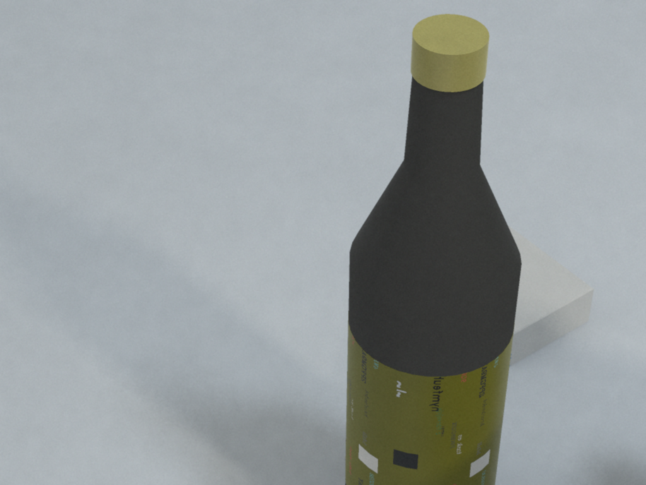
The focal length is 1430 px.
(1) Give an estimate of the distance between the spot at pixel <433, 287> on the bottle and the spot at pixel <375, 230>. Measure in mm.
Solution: 36 mm
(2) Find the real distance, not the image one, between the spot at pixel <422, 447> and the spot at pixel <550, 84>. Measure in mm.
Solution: 481 mm
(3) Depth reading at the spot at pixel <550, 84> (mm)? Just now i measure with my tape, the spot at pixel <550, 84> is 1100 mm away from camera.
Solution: 1100 mm
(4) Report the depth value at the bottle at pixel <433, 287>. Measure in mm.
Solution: 616 mm
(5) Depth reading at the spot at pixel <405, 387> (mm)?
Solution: 651 mm
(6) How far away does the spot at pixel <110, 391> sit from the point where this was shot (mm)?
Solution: 850 mm
